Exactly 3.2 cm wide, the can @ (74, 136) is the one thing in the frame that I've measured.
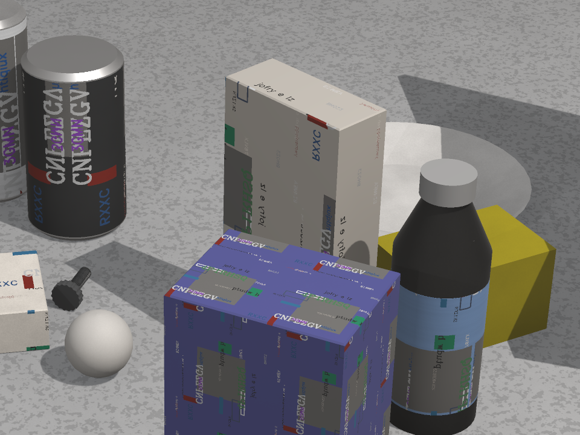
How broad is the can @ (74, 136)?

3.2 cm

